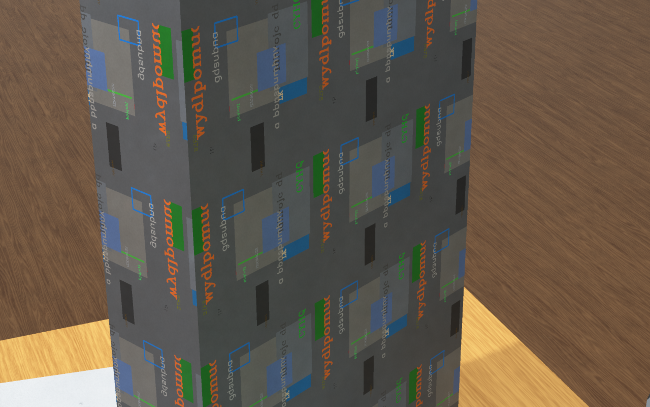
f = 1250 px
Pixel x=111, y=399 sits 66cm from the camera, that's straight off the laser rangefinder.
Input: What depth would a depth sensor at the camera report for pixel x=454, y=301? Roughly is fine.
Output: about 59cm
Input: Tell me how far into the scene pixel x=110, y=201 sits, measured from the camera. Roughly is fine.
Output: about 47cm
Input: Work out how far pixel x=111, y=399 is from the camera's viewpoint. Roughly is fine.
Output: 66cm
